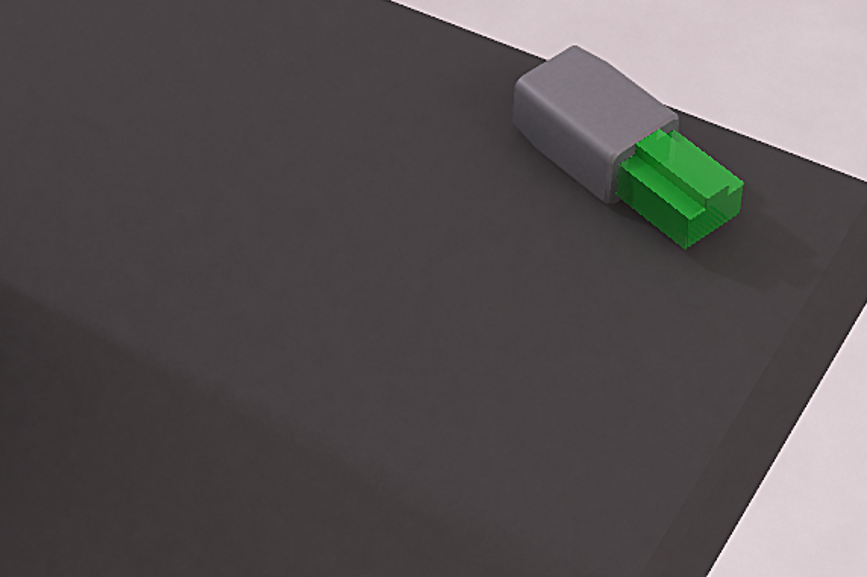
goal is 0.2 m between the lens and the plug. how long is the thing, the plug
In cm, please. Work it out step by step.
Depth: about 43.2 cm
Opposite edges: (530, 71), (721, 223)
Apparent size = sqrt((721 - 530)^2 + (223 - 71)^2) = 244 px
Focal length: about 2870 px
True size = depth * apparent size / focal length = 43.2 * 244 / 2870 = 3.7 cm
